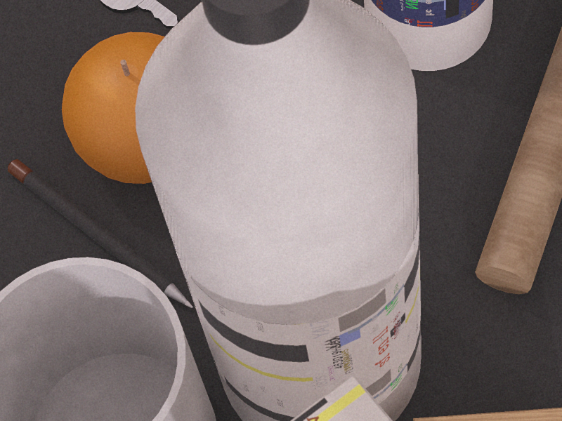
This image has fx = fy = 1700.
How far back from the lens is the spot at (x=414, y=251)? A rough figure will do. 24 inches
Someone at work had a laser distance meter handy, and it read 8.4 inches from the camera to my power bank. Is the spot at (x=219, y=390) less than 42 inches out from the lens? yes
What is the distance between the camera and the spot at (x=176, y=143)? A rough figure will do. 20 inches
